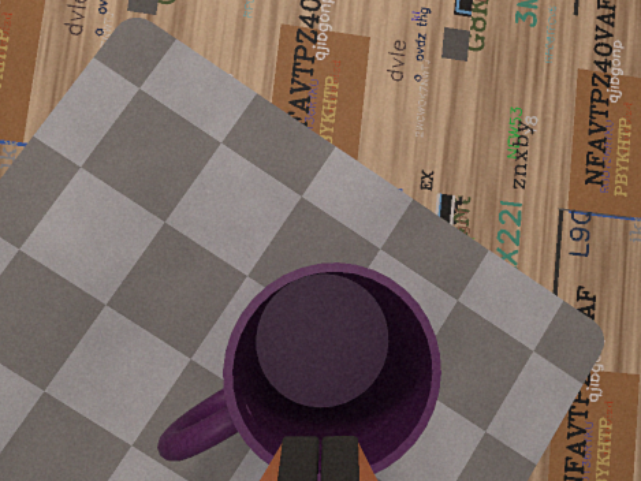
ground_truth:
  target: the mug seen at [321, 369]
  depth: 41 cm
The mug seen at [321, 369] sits 41 cm from the camera.
